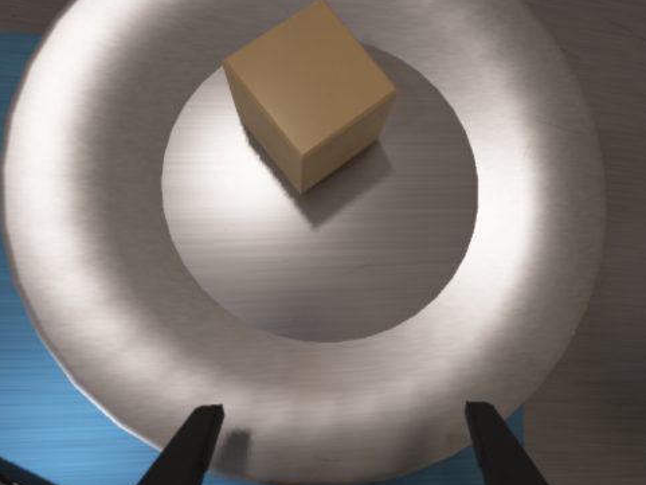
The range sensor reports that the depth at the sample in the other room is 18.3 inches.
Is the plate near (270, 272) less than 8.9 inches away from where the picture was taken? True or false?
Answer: true
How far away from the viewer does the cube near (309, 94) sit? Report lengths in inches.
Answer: about 6.3 inches
